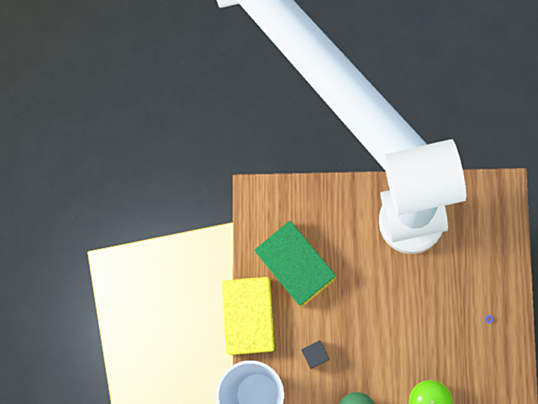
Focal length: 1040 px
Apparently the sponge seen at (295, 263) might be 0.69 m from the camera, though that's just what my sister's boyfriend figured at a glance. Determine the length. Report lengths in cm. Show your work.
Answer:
Distance from the camera ~ 147.8 cm
Edges: (271, 235), (318, 292)
Size in pixels = sqrt((318 - 271)**2 + (292 - 235)**2) = 74 px
True size = distance from the camera * size in pixels / focal length = 147.8 * 74 / 1040 = 10.5 cm
